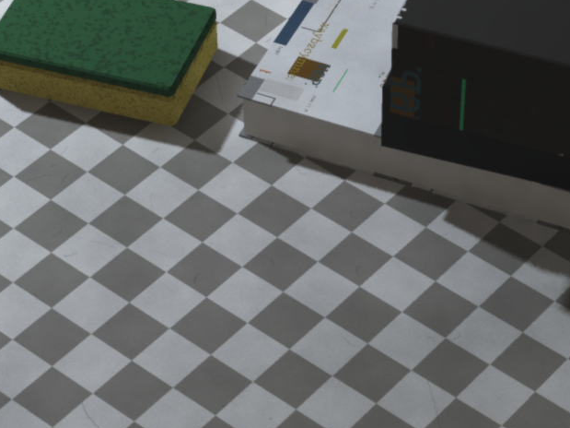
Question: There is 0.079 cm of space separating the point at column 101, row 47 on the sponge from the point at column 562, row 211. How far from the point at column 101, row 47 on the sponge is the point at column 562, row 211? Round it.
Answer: 0.079 cm can't be right. It looks like about 22 cm.

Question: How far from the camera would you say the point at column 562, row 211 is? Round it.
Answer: About 95 cm

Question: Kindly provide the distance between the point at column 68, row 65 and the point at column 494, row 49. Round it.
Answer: About 22 cm

